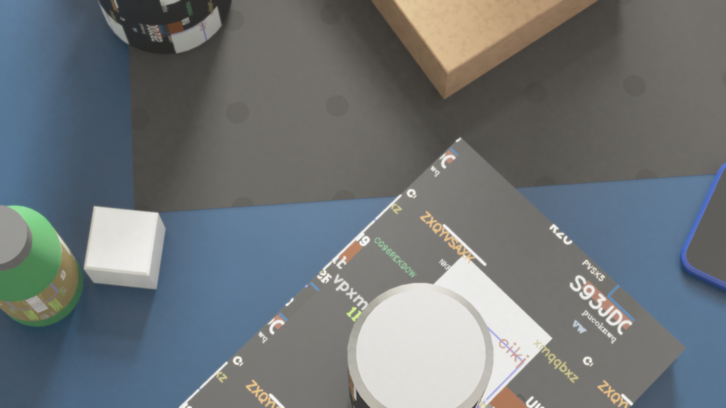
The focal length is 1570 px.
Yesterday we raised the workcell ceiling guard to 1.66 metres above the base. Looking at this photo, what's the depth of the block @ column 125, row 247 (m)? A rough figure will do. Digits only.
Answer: 0.83
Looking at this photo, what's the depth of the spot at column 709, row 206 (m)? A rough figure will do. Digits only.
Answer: 0.87
